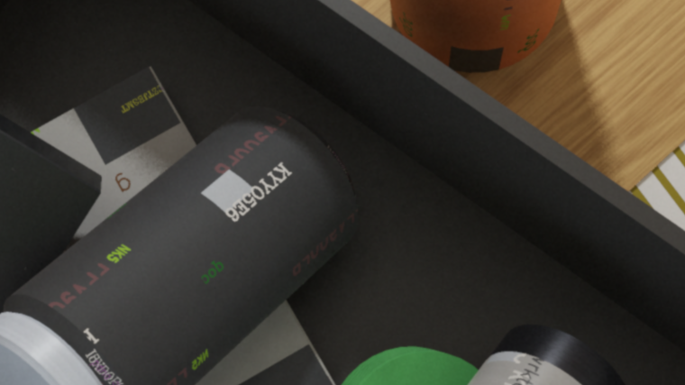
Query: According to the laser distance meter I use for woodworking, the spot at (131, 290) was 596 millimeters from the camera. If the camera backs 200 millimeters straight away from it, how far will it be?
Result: Going by the figure you gave, it's 796 millimeters.
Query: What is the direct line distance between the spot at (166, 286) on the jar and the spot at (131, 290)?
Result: Taking depth into account, the spot at (166, 286) on the jar and the spot at (131, 290) are 16 millimeters apart.
